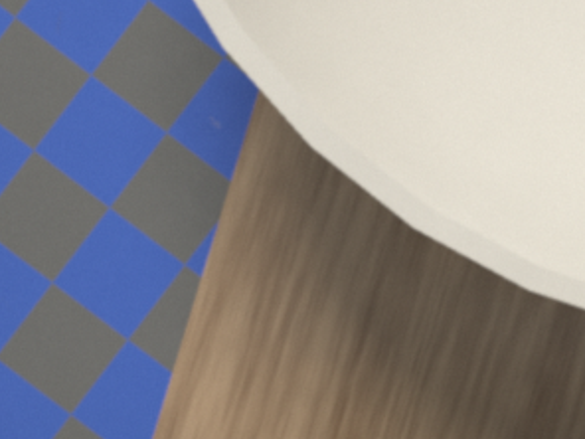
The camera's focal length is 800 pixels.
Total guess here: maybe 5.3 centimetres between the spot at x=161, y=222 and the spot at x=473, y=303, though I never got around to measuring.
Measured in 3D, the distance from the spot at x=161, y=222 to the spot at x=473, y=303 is 6.2 centimetres.
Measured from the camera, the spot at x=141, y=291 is 16.1 centimetres away.
